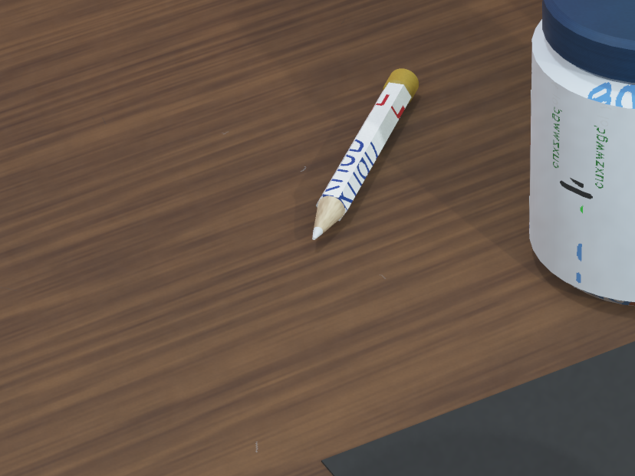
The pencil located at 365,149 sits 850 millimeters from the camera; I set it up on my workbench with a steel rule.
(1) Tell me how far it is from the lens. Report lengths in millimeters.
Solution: 850 millimeters.
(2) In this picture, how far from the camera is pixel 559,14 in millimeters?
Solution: 751 millimeters.
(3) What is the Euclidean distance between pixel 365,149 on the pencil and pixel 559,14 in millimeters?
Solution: 119 millimeters.
